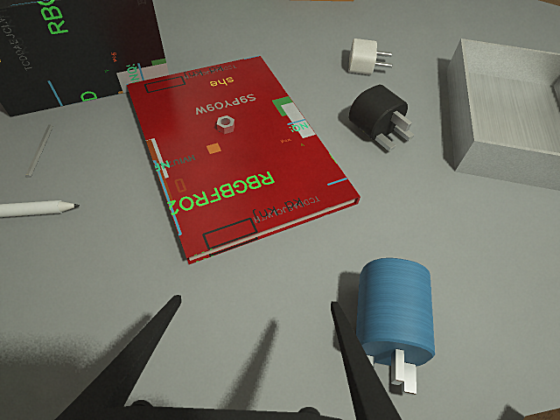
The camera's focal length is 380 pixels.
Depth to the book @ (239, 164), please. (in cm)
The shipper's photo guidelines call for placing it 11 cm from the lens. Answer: 28.3 cm
